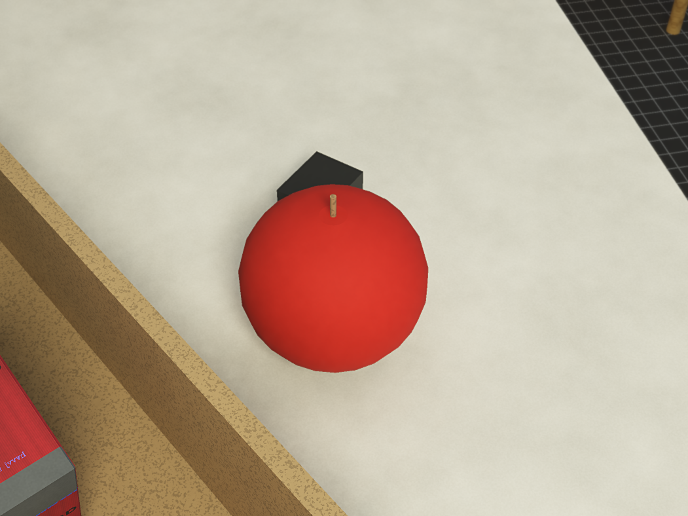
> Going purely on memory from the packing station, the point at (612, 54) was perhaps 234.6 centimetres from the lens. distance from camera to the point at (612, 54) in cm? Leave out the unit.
204.2
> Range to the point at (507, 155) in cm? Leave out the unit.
53.1
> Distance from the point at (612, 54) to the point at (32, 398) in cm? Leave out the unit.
182.4
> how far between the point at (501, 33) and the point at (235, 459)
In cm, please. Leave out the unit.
36.5
